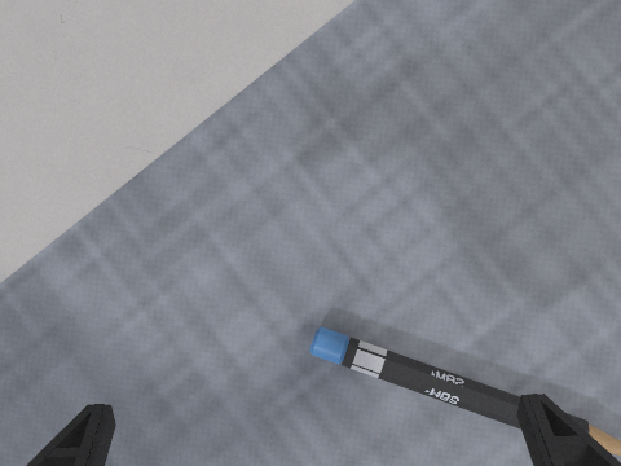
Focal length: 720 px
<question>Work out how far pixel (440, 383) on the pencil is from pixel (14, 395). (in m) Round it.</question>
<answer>0.13 m</answer>
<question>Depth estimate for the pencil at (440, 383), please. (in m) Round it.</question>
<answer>0.21 m</answer>
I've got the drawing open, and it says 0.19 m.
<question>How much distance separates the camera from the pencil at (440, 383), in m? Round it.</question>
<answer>0.19 m</answer>
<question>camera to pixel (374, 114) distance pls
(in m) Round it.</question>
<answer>0.2 m</answer>
